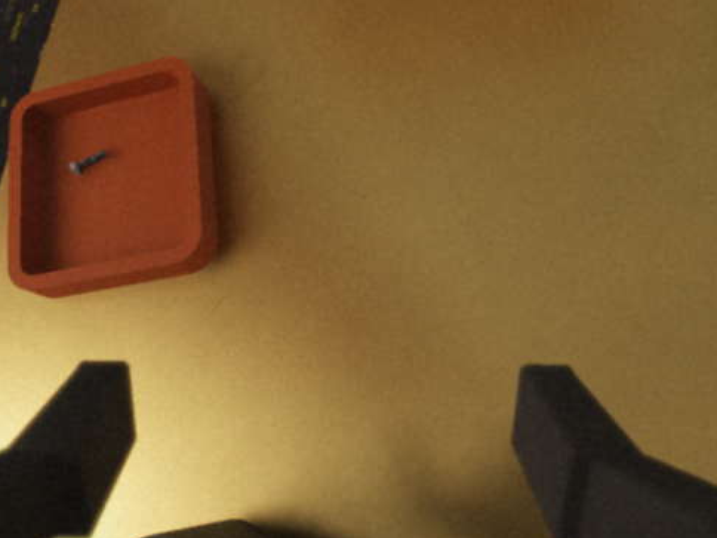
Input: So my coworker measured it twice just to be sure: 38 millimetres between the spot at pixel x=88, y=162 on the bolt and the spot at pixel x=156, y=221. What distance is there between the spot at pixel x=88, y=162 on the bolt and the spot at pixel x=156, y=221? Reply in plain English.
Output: The 3D distance between the spot at pixel x=88, y=162 on the bolt and the spot at pixel x=156, y=221 comes to 38 millimetres.
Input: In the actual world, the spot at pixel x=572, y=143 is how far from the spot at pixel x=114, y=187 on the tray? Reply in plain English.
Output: Straight-line distance, the spot at pixel x=114, y=187 on the tray to the spot at pixel x=572, y=143: 164 millimetres.
